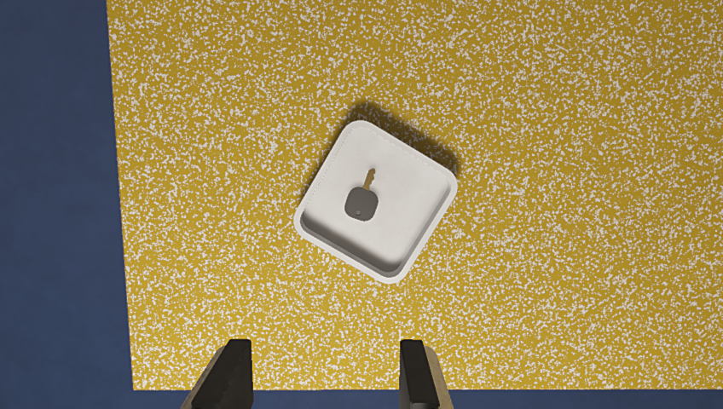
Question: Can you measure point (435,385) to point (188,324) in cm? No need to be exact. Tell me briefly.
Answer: About 36 centimeters.

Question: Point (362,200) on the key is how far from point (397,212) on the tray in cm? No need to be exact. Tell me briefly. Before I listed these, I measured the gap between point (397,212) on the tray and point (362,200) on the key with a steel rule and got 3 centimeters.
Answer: 3 centimeters

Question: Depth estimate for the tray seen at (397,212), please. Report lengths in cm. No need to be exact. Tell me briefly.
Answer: It's 39 centimeters away.

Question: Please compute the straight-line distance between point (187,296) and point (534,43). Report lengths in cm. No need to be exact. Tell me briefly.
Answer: 34 centimeters

